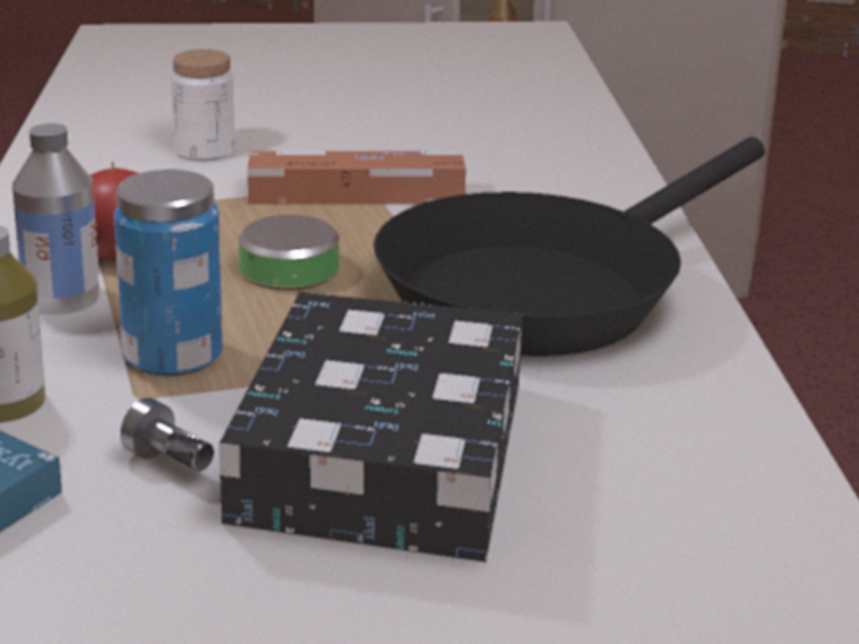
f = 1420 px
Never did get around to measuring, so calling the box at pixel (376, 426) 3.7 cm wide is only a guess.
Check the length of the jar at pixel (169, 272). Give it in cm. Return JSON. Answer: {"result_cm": 14.9}
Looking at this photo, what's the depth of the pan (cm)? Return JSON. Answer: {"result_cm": 121.3}
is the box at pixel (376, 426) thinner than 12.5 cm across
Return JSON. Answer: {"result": false}
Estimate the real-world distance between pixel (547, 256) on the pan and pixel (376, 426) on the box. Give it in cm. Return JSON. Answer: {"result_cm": 40.2}
